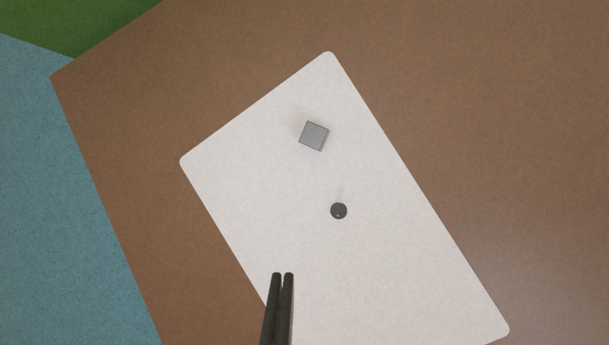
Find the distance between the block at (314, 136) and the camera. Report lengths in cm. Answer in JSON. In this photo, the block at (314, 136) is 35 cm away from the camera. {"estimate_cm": 35}
